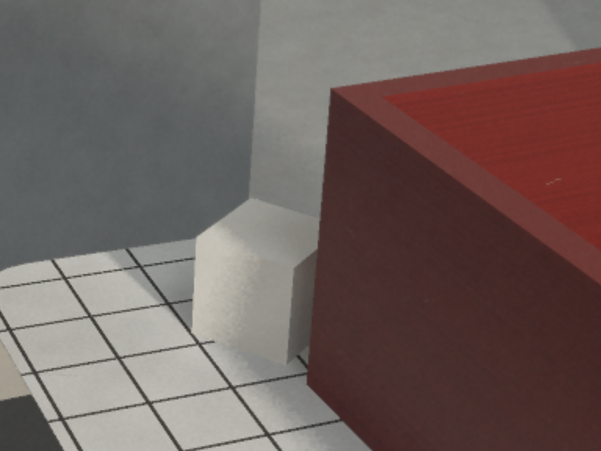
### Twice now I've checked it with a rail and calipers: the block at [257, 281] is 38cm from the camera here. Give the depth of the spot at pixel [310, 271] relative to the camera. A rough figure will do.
That's 38cm.

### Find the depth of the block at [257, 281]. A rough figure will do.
It's 38cm away.

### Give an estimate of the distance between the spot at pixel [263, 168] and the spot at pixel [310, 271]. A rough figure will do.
I get 208cm.

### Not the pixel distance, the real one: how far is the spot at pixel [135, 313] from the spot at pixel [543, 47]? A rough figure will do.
Straight line: 264cm.

